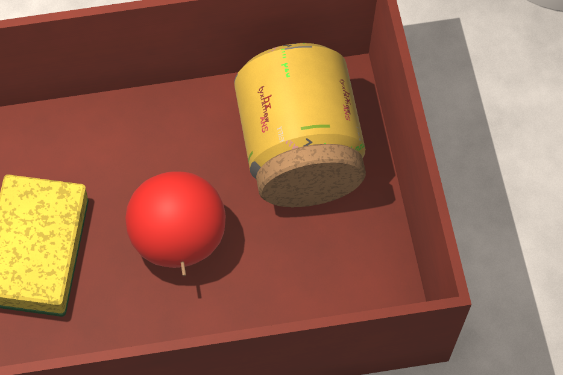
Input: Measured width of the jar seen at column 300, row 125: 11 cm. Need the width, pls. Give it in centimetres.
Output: 11
